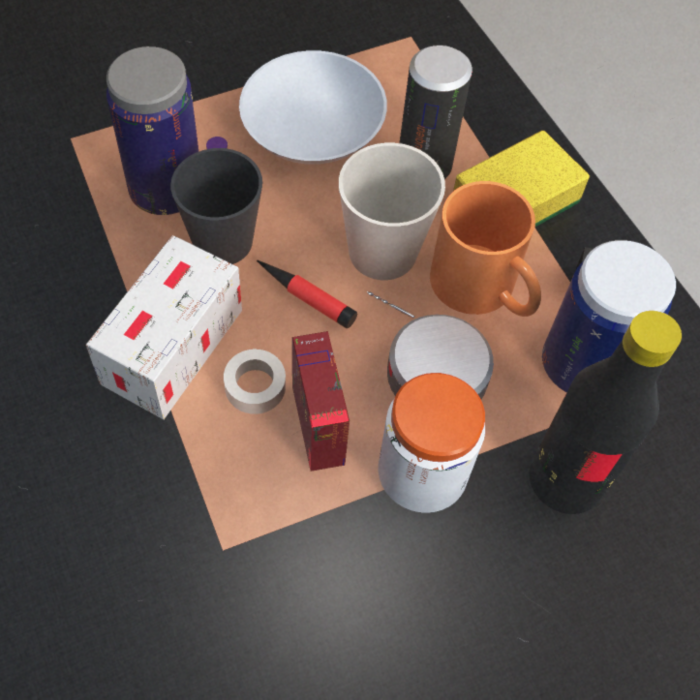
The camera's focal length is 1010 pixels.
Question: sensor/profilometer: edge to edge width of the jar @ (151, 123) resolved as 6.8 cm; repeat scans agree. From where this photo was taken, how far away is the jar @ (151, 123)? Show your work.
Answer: Physical size ≈ 6.8 cm (given)
Endpoints: (116, 137), (194, 124)
Apparent size = √((194 − 116)² + (137 − 124)²) = 79 px
Depth = focal length × physical size ÷ apparent size = 1010 × 6.8 ÷ 79 = 86.9 cm
